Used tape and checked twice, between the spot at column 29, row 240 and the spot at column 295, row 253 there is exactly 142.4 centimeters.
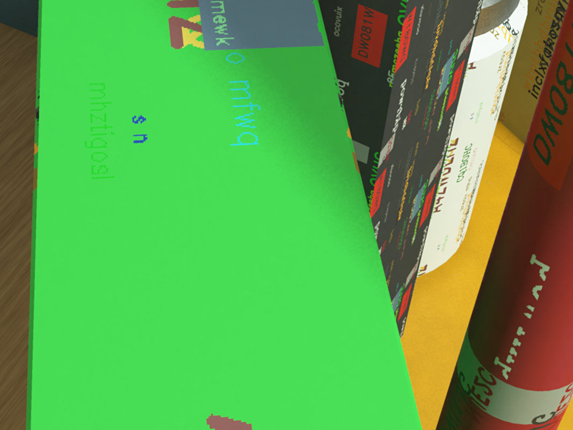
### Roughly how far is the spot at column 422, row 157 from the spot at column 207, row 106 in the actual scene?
11.7 centimeters

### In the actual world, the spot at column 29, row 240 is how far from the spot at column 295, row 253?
142.4 centimeters

